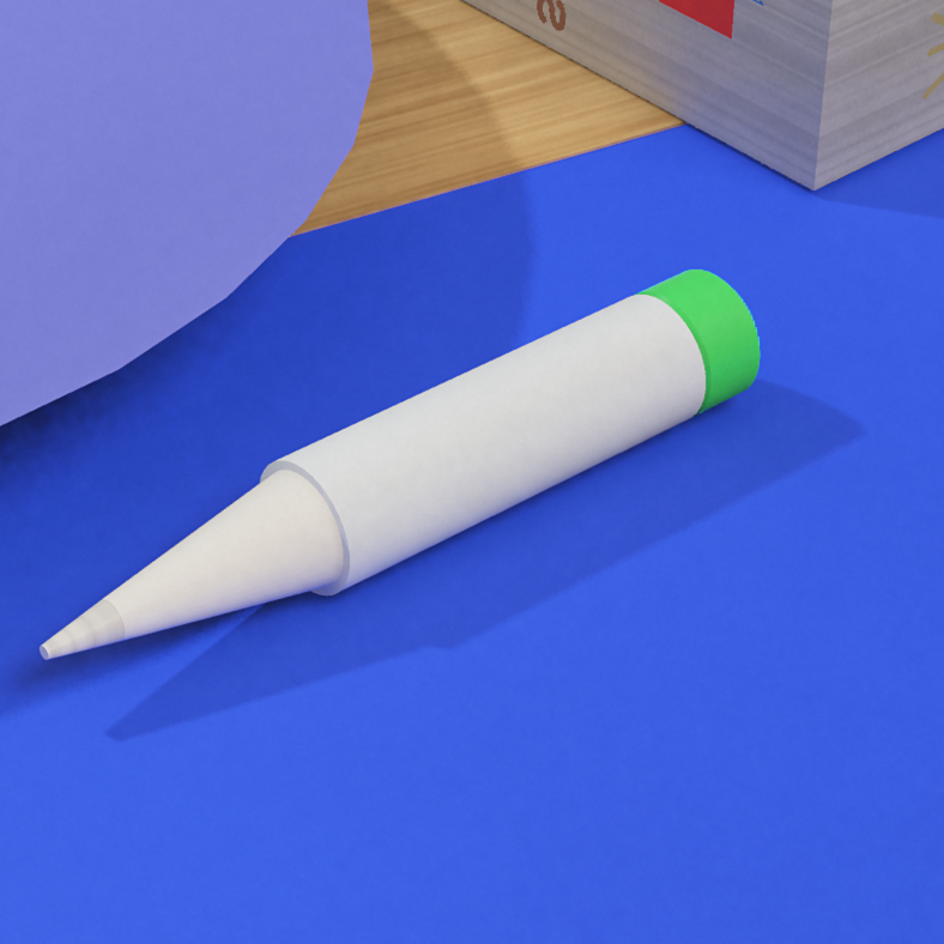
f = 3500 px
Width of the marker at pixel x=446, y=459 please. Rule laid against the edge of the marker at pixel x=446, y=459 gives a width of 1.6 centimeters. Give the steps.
True size = 1.6 cm (as stated)
There's nothing to calculate: the width is 1.6 cm.
